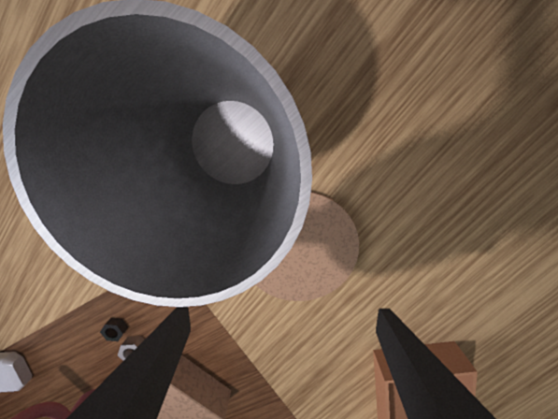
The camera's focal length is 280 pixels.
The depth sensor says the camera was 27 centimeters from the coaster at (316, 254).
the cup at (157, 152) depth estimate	18.9 centimeters
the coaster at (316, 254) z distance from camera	27 centimeters
